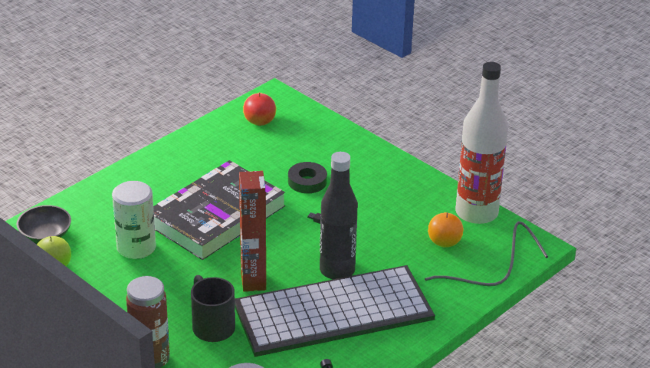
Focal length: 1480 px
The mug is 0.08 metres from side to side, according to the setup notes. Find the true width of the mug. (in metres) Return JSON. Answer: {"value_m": 0.08}
